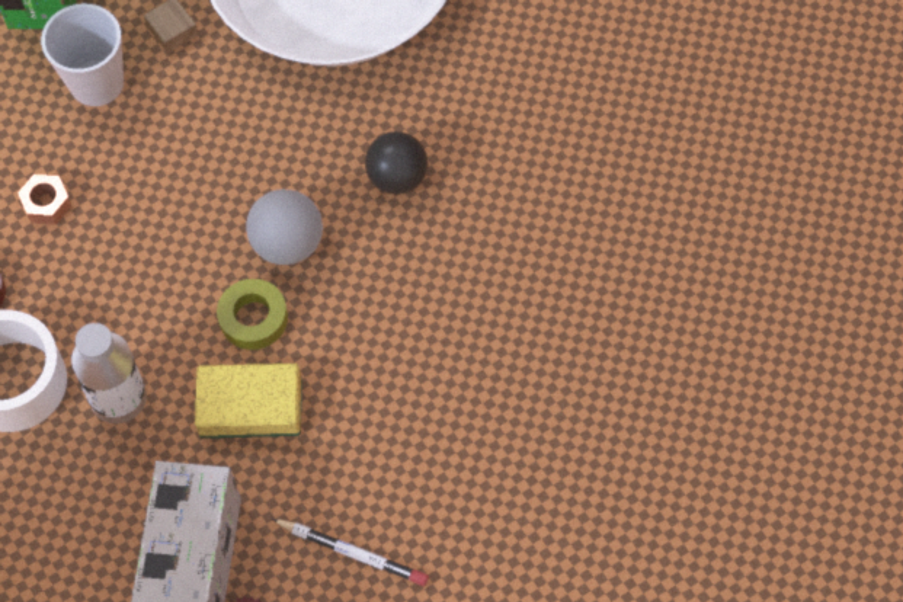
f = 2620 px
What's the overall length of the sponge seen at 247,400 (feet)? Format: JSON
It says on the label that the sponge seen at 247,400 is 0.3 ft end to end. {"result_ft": 0.3}
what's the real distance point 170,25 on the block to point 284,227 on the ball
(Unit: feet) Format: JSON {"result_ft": 0.9}
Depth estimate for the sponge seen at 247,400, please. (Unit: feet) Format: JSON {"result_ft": 7.6}
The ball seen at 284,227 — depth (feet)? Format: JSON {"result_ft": 7.7}
